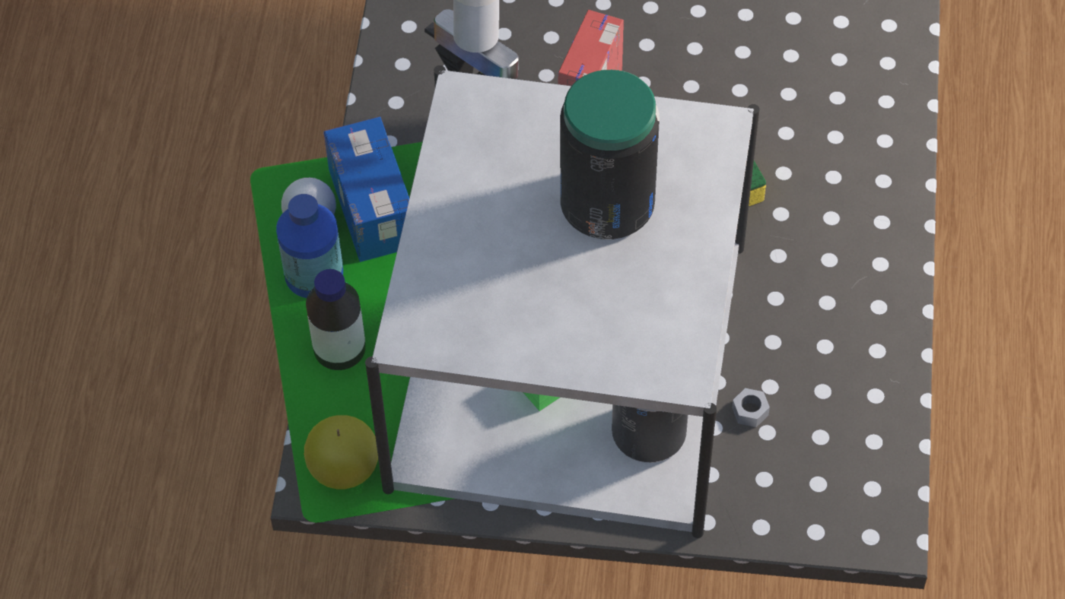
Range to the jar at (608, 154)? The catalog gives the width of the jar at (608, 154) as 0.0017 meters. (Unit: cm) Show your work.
0.0017 meters can't be right, so I'll go by the picture.
True span ≈ 8.7 cm
Edges: (560, 154), (657, 154)
Apparent span = 657 - 560 = 97 px
Focal length ≈ 2430 px
Distance = focal length * true span / apparent span = 2430 * 8.7 / 97 = 217.9 cm
